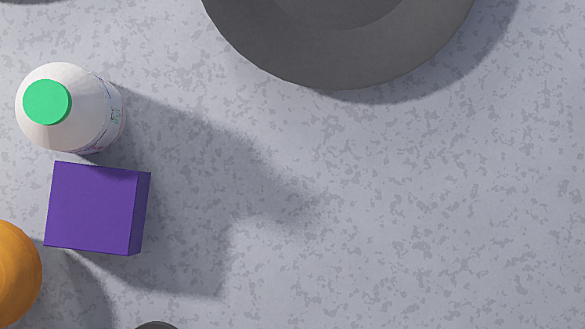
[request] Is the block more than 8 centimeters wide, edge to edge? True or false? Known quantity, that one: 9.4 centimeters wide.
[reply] True.
